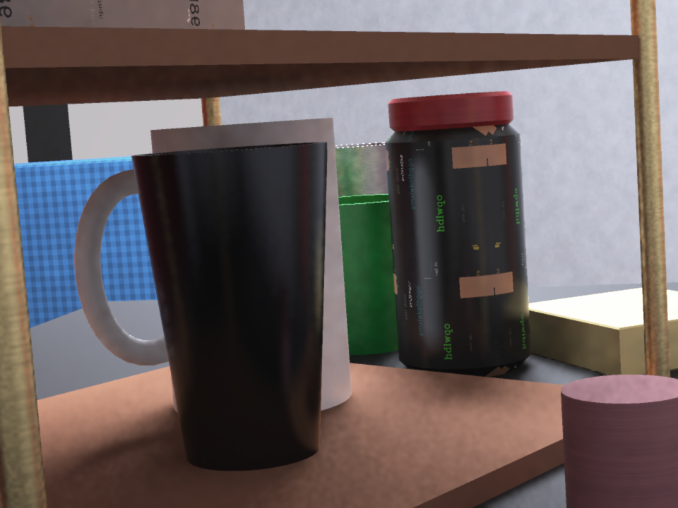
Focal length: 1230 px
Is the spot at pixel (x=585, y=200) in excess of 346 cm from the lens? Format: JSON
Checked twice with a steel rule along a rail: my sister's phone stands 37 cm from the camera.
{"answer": true}
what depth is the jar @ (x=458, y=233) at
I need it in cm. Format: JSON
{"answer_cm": 55}
